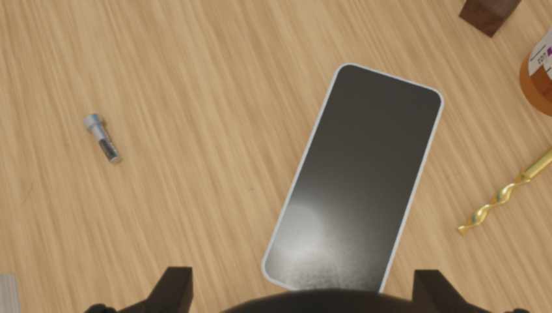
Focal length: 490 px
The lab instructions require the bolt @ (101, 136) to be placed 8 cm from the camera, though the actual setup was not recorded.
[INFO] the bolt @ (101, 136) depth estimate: 31 cm.
